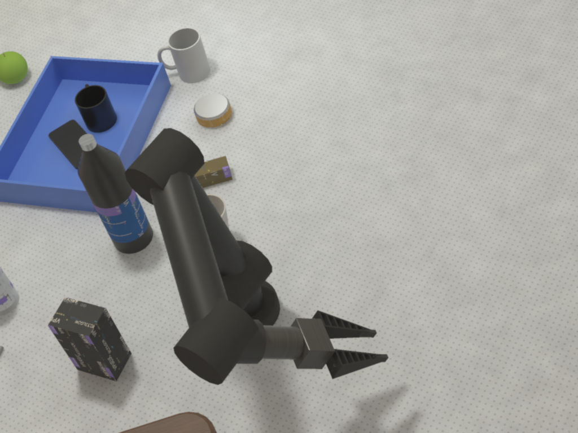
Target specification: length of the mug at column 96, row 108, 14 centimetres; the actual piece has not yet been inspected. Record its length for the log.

12 centimetres

